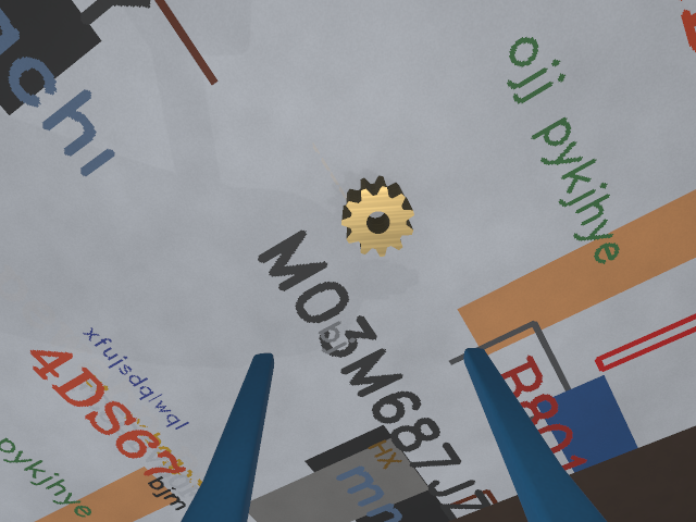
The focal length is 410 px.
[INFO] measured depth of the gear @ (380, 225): 0.154 m
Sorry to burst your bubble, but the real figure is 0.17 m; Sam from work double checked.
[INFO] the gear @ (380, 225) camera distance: 0.17 m
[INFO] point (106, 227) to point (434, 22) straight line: 0.163 m
